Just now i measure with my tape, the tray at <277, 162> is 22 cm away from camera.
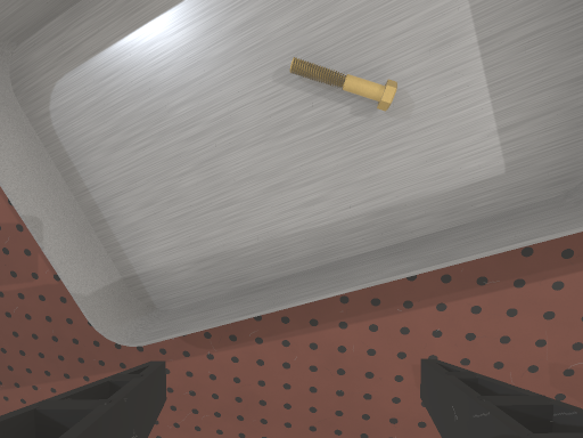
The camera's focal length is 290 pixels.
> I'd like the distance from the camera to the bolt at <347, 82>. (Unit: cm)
18.4 cm
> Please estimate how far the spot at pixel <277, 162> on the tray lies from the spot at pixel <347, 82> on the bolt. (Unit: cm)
7.3 cm
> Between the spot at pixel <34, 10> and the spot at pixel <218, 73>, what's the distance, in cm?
12.9 cm
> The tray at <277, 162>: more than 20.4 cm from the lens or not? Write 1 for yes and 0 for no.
1
